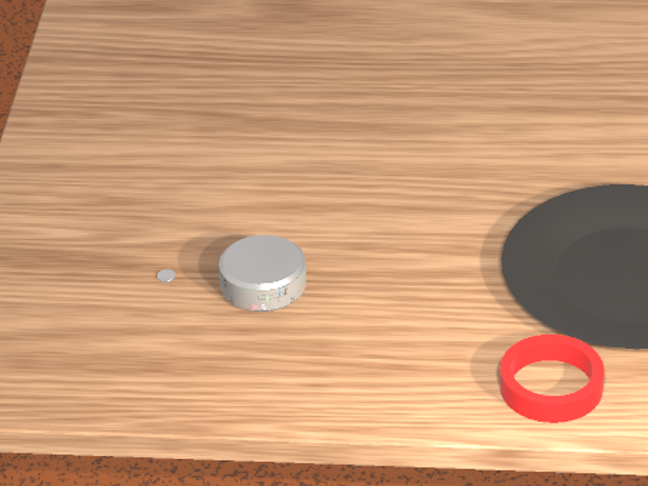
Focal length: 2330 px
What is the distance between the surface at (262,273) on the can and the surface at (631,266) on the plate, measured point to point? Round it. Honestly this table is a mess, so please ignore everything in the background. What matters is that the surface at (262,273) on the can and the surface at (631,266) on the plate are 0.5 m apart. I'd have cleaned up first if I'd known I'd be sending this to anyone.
0.5 m
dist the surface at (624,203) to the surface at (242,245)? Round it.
around 0.5 m
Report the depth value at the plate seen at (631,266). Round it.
around 3.1 m
